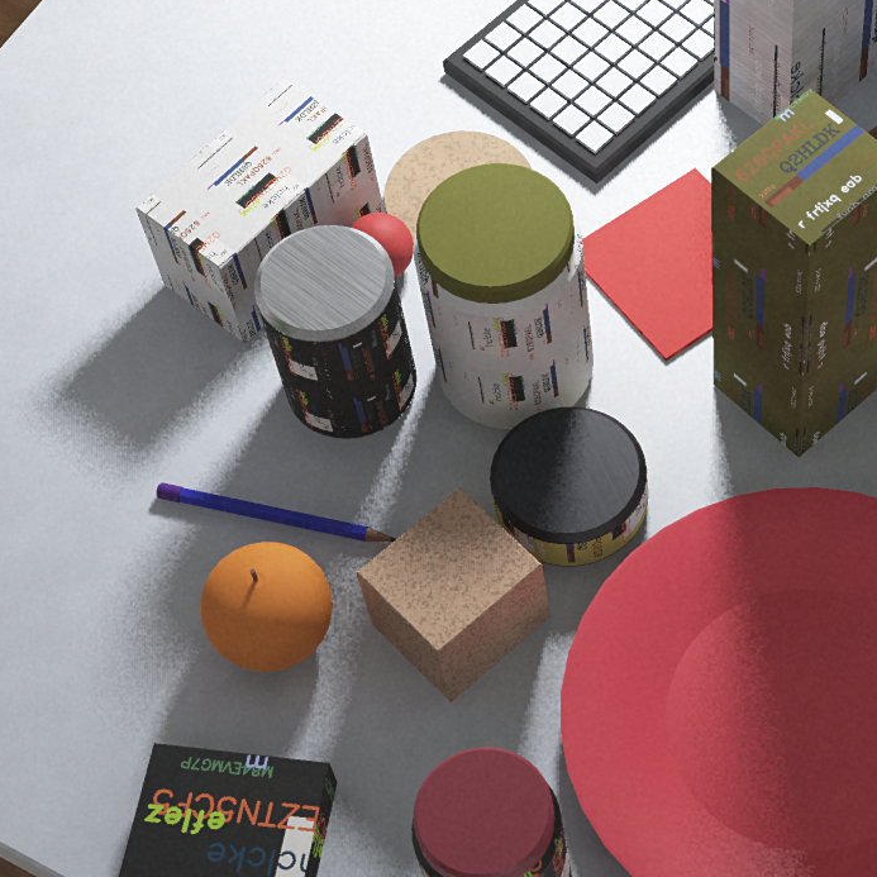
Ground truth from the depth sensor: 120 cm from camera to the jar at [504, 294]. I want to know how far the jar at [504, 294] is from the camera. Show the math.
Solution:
Distance from the camera = 120.0 cm (from the question)
No estimate is needed, so the answer is 120.0 cm.
